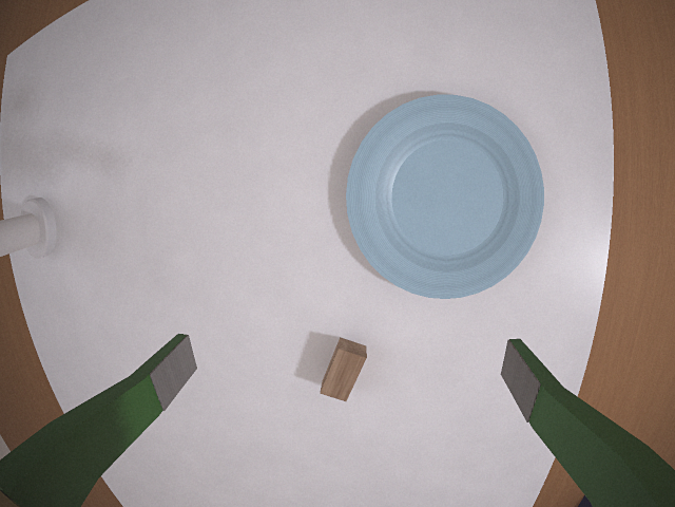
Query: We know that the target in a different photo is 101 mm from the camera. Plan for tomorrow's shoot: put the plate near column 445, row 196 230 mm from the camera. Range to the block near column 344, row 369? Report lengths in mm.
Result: 342 mm
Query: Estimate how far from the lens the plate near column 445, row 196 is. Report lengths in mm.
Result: 313 mm
